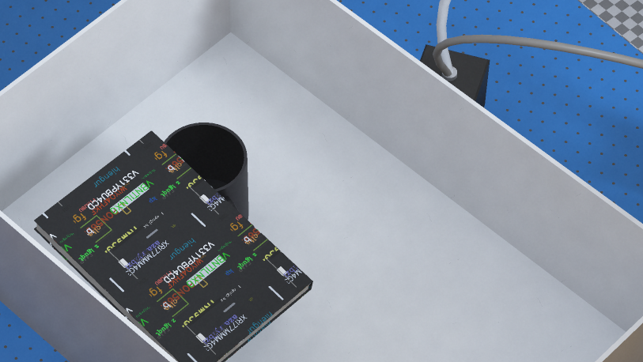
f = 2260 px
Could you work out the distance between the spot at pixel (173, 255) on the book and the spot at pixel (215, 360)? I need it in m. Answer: around 0.11 m
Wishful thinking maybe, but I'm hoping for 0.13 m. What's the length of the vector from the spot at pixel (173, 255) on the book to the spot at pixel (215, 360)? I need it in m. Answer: around 0.11 m
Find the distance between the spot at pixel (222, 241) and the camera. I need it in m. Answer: around 2.11 m
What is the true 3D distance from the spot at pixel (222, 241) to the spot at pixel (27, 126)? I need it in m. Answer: around 0.24 m
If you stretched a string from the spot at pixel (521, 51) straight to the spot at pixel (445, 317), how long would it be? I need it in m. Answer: around 0.35 m
